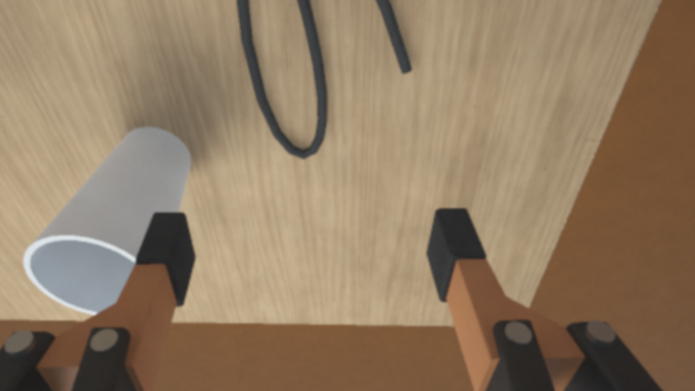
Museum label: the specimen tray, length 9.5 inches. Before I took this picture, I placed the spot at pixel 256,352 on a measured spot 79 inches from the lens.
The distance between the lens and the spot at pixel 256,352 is 79 inches.
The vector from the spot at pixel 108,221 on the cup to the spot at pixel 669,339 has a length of 87 inches.
